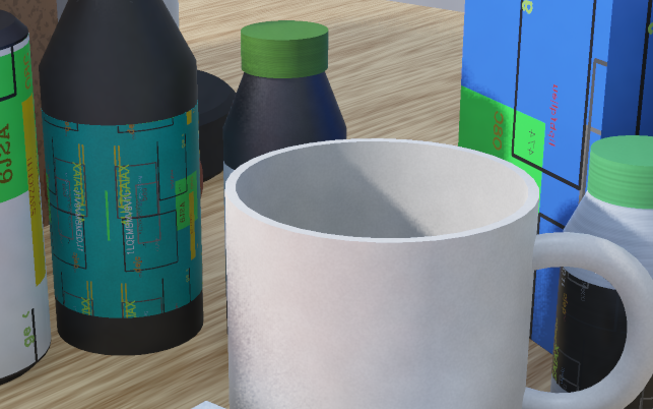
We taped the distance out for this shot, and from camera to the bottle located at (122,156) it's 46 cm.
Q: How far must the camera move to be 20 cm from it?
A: 26 cm.
